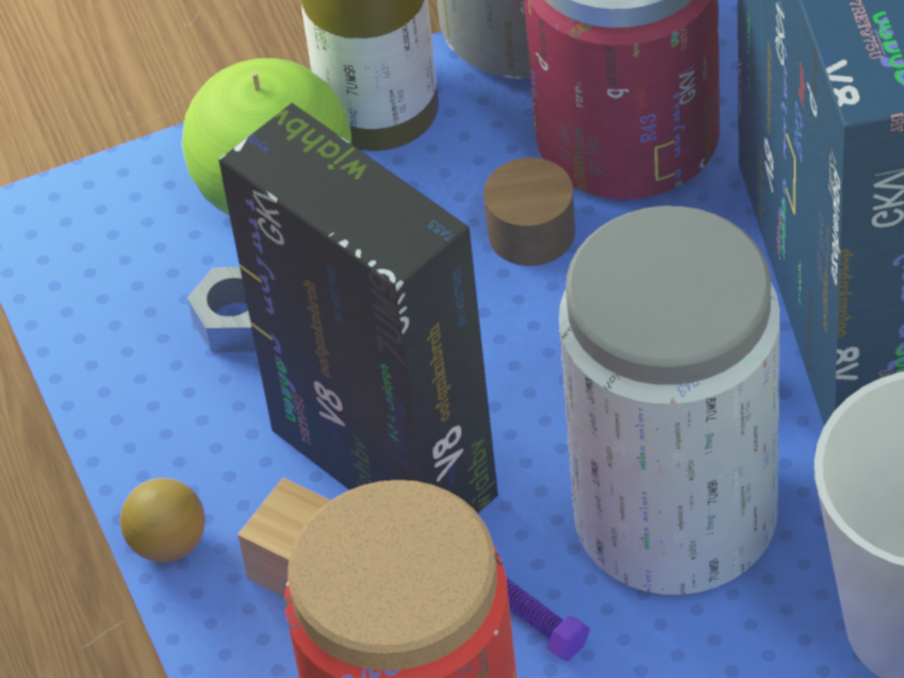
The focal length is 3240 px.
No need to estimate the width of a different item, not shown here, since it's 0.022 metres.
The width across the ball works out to 0.033 metres.
